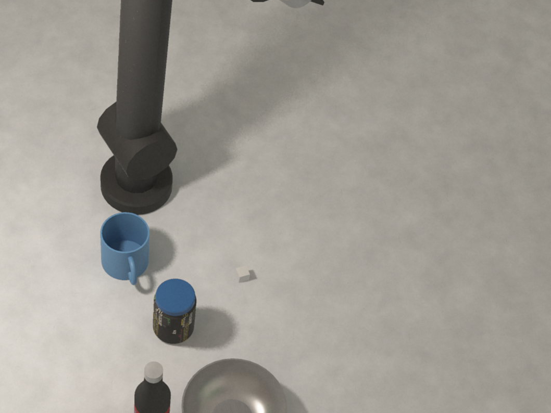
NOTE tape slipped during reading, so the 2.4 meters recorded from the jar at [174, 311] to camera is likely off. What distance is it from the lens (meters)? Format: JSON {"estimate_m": 2.04}
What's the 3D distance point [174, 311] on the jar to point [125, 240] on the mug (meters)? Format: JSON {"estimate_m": 0.26}
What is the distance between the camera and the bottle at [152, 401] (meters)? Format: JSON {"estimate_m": 1.9}
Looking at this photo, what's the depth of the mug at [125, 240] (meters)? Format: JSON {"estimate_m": 2.25}
